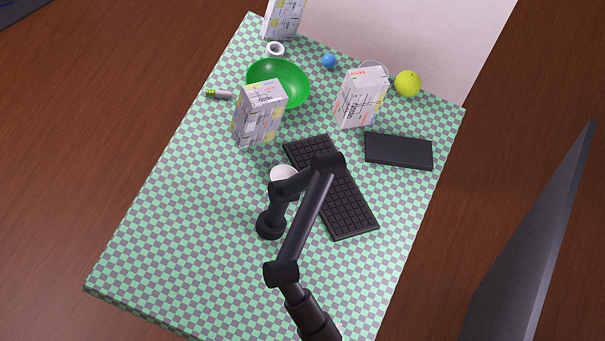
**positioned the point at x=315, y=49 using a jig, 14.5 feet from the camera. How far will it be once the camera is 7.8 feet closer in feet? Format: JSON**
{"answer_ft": 6.7}

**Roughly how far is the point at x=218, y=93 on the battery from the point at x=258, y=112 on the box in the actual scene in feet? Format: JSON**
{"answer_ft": 0.9}

